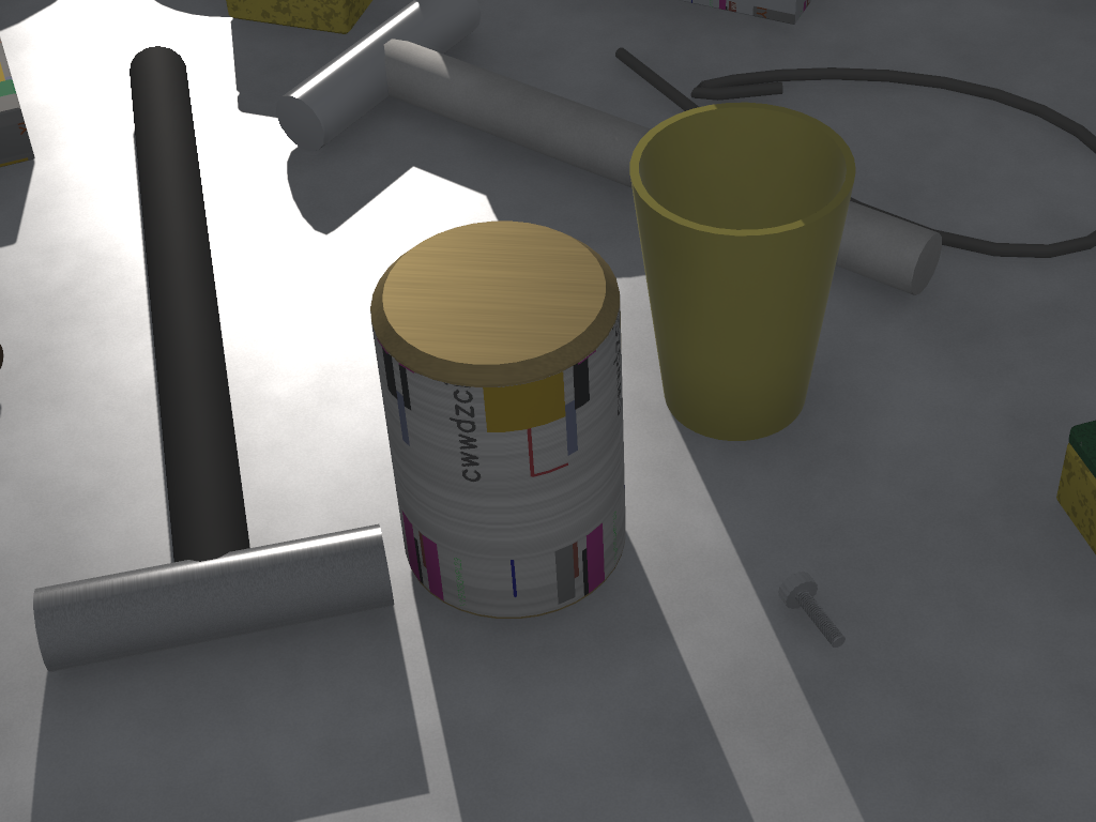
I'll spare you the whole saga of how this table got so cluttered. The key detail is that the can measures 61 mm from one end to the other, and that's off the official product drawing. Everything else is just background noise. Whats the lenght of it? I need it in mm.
The overall length of the can works out to 61 mm.
